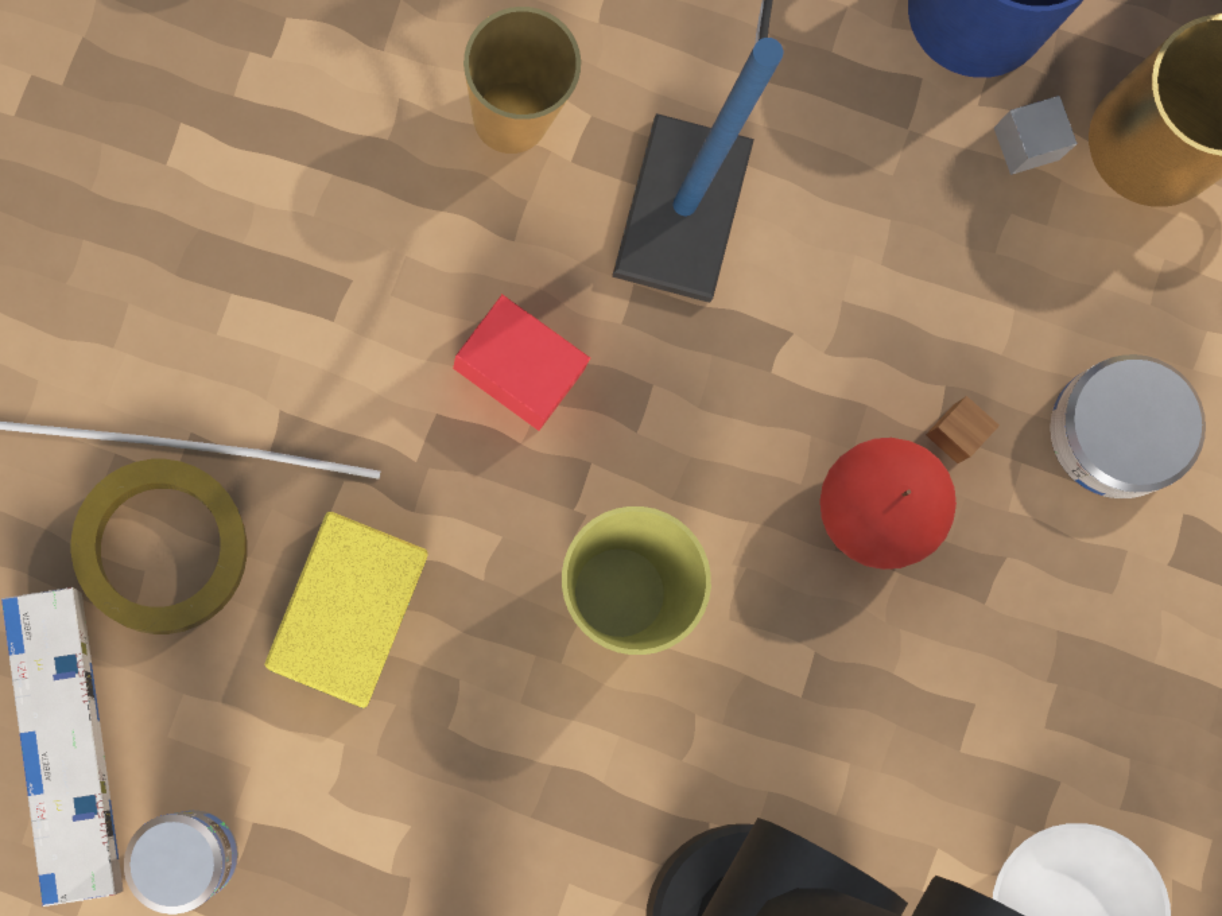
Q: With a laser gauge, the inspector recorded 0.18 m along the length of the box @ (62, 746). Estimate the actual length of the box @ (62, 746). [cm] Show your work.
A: Real span = 18.0 cm (as stated)
So the length is 18.0 cm.
